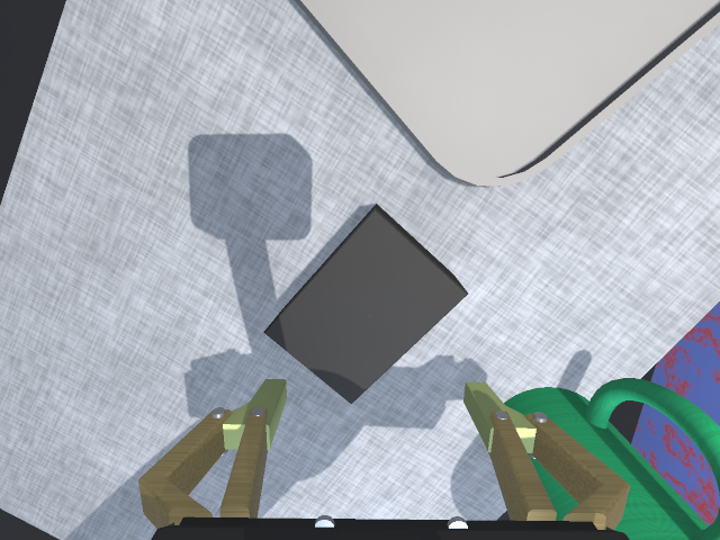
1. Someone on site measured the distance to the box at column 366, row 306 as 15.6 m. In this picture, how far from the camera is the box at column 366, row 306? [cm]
About 15.6 cm, going by the photo. Is 15.6 m a typo?
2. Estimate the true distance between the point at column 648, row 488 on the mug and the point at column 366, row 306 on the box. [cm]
13.3 cm
